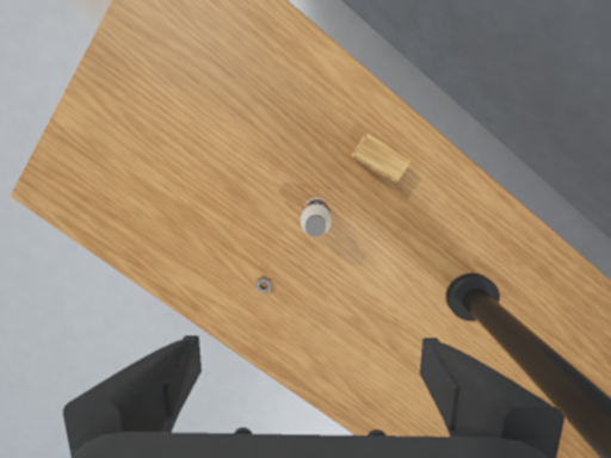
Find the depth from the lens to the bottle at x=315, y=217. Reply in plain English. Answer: 0.425 meters, roughly.
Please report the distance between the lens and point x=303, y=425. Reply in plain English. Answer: Roughly 1.402 meters from the viewpoint.
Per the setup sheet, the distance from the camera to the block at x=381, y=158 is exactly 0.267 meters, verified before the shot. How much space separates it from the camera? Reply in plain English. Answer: I'll go with the given 0.267 meters.
